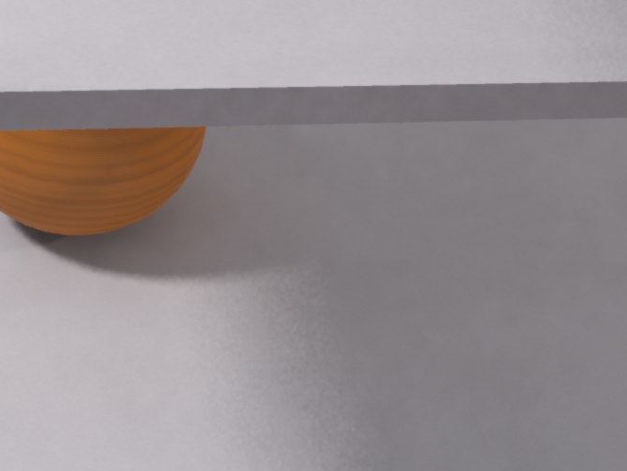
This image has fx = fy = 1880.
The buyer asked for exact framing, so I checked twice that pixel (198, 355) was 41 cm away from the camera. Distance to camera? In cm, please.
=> 41
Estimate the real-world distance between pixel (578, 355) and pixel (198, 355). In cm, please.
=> 9
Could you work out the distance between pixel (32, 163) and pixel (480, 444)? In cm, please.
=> 11
